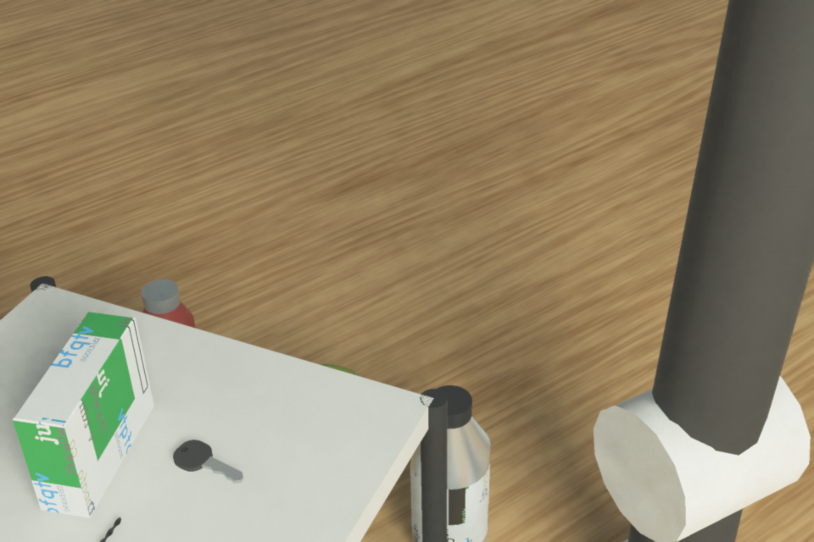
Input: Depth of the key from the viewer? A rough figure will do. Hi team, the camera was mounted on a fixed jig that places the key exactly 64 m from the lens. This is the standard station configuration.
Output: Roughly 64 centimeters. The 64 m figure must have the wrong number or unit.
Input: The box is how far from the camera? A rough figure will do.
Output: Around 59 centimeters.
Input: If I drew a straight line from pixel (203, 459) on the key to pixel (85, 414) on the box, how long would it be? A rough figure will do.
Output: The distance is about 8 centimeters.
